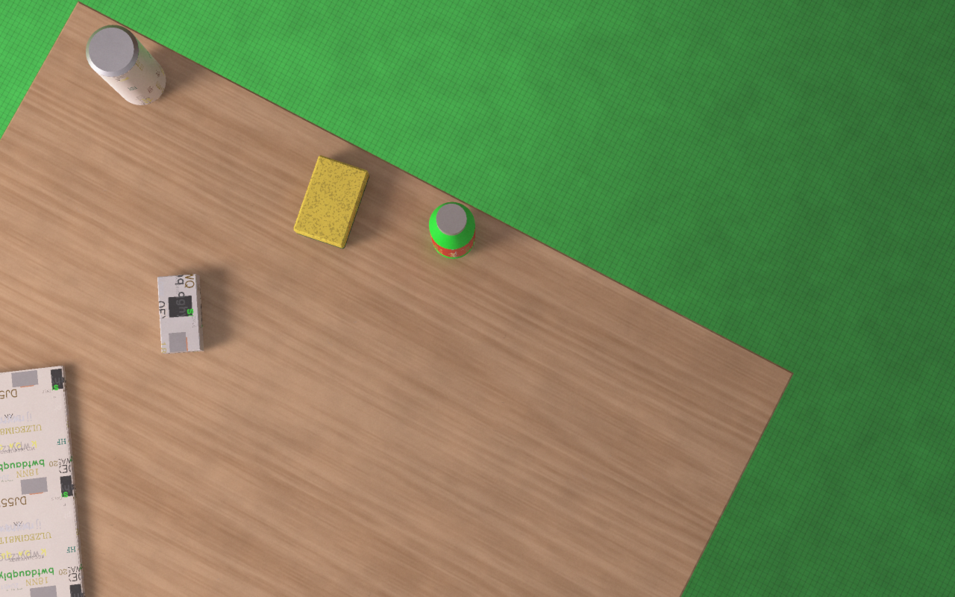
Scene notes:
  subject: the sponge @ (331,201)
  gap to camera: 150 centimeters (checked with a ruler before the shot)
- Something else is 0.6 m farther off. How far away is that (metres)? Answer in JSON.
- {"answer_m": 2.1}
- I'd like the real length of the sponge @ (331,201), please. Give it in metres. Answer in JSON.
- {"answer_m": 0.09}
